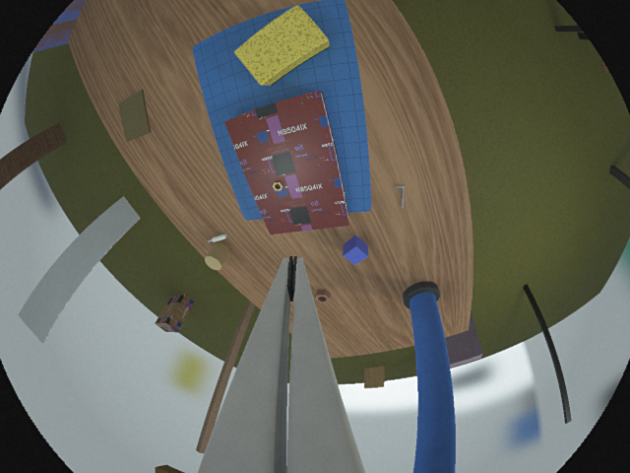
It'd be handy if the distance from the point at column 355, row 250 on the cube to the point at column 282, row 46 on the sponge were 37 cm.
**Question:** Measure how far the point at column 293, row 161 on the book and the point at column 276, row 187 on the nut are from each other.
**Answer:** ~5 cm

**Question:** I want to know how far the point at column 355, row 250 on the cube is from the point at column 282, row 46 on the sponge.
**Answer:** ~31 cm

